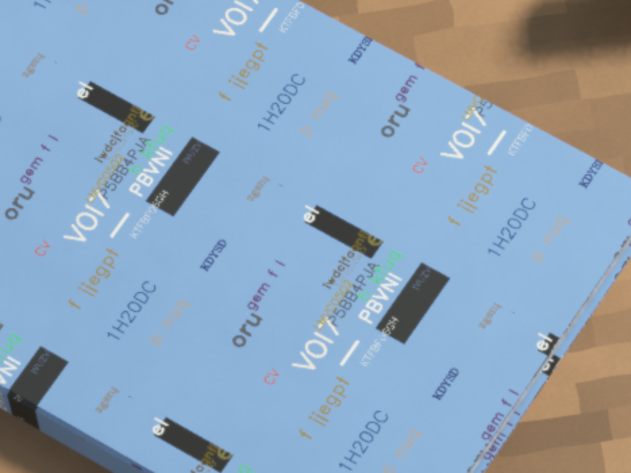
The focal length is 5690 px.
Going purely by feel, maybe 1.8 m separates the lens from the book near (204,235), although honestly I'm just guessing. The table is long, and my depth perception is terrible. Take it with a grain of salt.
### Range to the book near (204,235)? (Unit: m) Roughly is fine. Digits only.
1.3

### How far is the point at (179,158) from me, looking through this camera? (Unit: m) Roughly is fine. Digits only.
1.3

